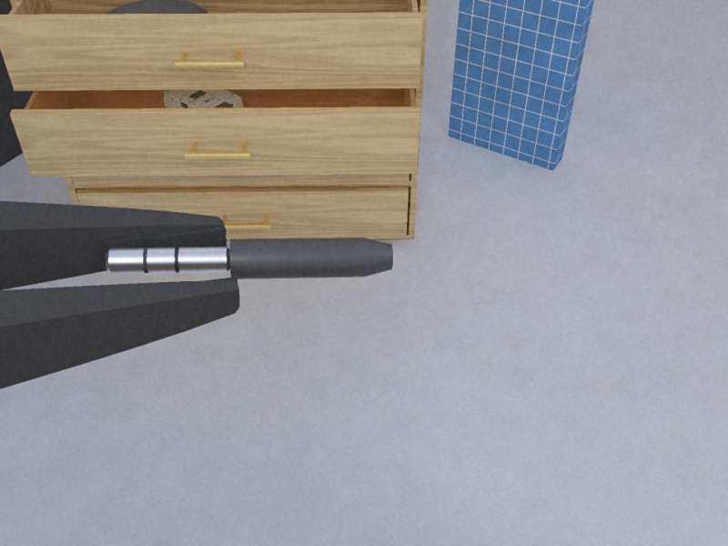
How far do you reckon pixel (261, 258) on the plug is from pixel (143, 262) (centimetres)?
approximately 2.9cm
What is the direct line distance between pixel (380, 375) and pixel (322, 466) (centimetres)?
approximately 20.4cm
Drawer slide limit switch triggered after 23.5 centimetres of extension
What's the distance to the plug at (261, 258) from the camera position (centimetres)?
approximately 20.1cm
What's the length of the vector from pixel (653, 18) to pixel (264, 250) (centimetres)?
approximately 245cm
